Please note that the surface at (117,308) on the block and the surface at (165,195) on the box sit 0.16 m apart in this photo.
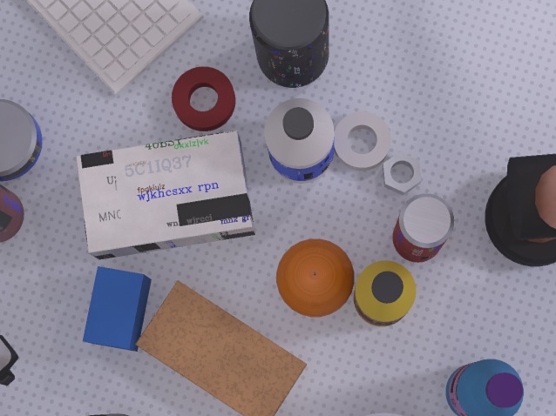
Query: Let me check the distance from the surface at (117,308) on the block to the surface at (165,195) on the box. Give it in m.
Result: 0.16 m, going by the figure you gave.
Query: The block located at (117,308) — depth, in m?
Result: It's 1.61 m away.
